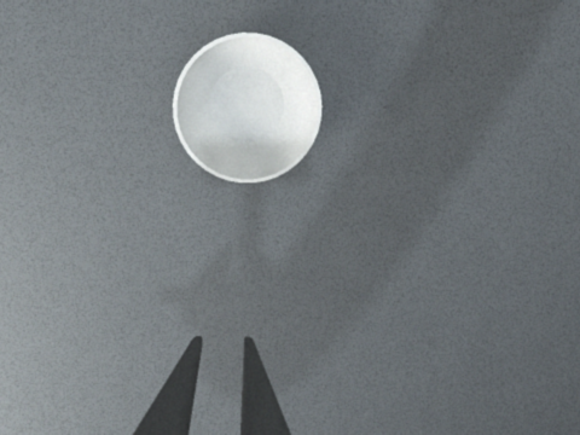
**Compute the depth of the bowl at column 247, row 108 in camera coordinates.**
~443 mm.

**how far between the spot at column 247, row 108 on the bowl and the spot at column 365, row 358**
~293 mm.

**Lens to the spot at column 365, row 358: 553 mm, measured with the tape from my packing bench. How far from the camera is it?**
553 mm.

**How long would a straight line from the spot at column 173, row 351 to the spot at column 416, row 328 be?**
~254 mm.

